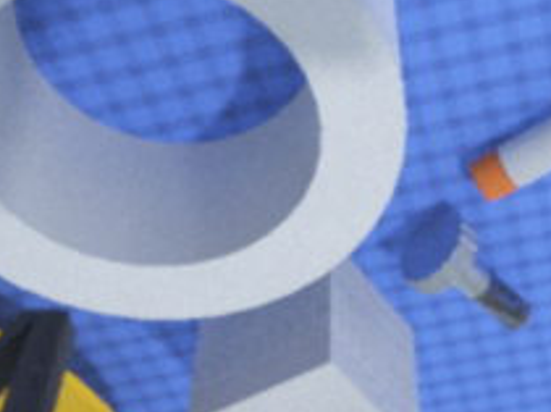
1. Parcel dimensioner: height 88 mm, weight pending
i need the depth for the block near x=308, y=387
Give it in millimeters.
261 mm.
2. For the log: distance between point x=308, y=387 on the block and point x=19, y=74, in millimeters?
108 mm.
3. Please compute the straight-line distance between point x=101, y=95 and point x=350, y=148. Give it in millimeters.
82 mm.
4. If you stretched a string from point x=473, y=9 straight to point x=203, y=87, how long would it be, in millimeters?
72 mm.
